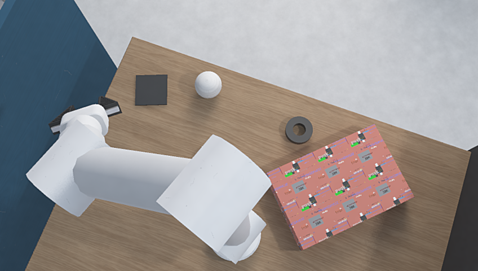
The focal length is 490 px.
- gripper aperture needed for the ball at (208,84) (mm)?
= 63
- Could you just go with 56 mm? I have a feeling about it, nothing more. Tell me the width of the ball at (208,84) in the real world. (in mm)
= 63
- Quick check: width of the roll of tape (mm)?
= 66
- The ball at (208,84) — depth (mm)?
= 1194
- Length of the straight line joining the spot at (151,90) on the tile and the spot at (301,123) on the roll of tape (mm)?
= 388
